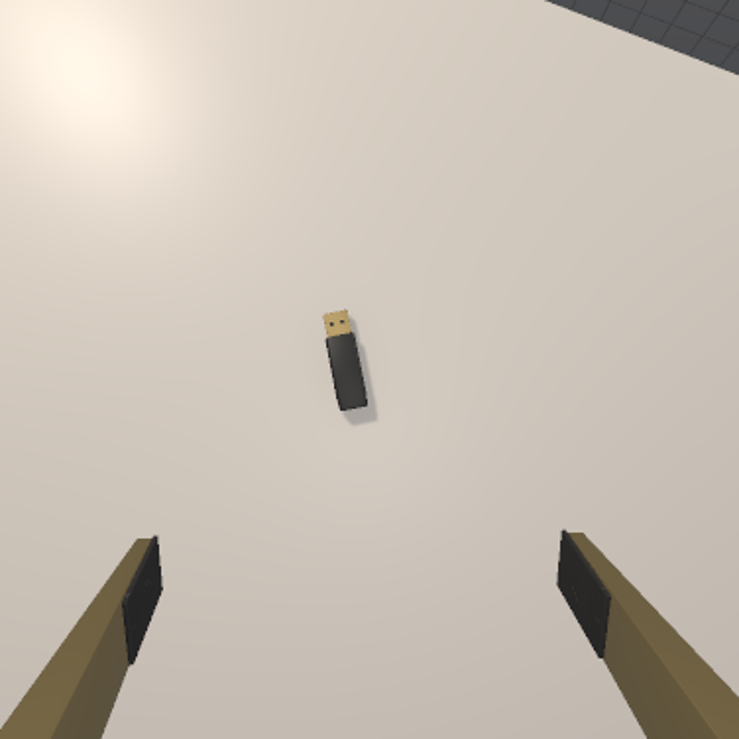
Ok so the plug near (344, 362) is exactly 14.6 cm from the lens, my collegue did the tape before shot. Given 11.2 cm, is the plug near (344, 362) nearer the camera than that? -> No.
